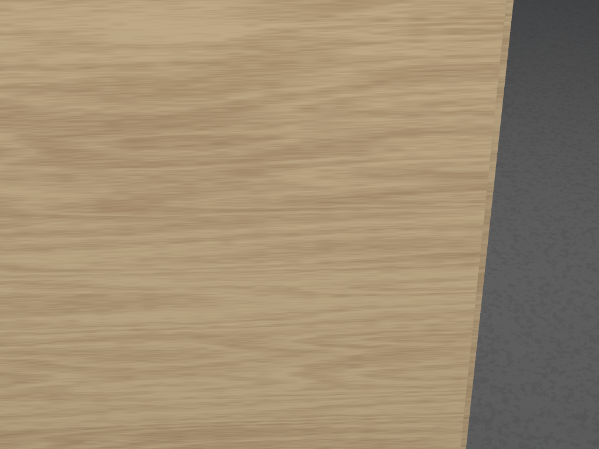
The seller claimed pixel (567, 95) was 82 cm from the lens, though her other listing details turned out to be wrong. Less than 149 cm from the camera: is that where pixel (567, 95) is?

no

